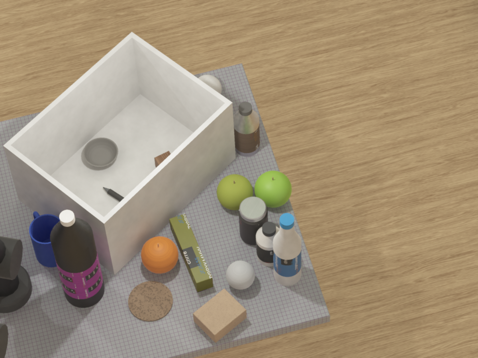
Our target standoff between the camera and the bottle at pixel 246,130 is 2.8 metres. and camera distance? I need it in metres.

3.5 metres

